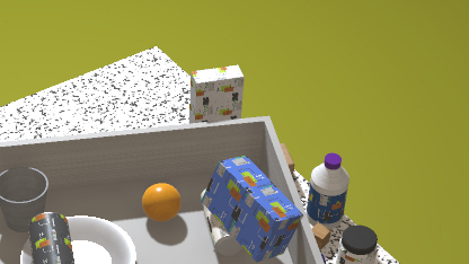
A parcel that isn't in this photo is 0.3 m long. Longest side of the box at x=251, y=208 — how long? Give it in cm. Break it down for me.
Depth ≈ 198.2 cm
Edge pixels: (214, 170), (287, 245)
Span in the image = √((287 − 214)² + (245 − 170)²) = 105 px
Focal length ≈ 1160 px
Actual span = depth × span in the image ÷ focal length = 198.2 × 105 ÷ 1160 = 17.9 cm
